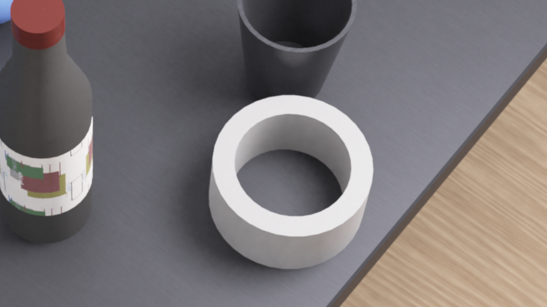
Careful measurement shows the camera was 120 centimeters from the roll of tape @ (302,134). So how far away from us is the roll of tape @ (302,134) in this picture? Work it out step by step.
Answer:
Distance from the camera ≈ 120.0 cm (given)
There's nothing to calculate: the depth is 120.0 cm.
